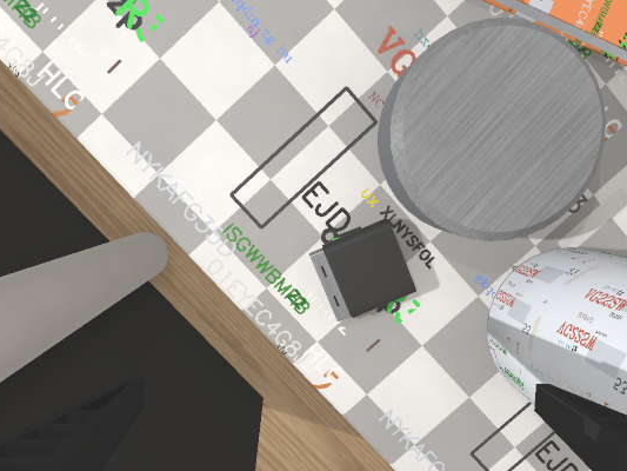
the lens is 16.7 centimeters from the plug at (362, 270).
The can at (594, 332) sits 12.2 centimeters from the camera.
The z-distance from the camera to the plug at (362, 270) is 16.7 centimeters.
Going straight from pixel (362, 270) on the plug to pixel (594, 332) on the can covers 7 centimeters.
